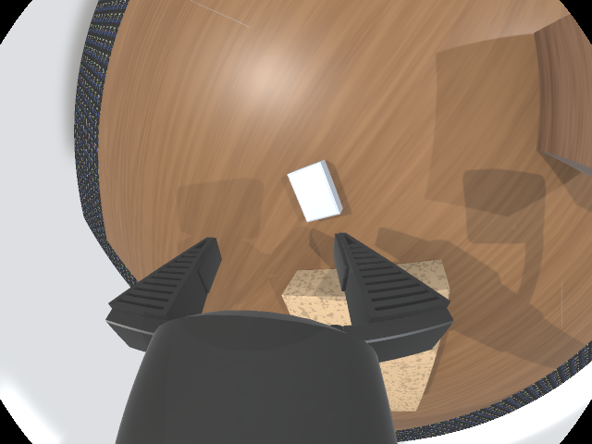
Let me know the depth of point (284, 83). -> 101 mm
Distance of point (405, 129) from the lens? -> 89 mm
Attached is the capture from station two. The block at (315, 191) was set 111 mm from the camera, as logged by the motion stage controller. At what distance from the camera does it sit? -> 111 mm
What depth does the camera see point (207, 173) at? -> 148 mm
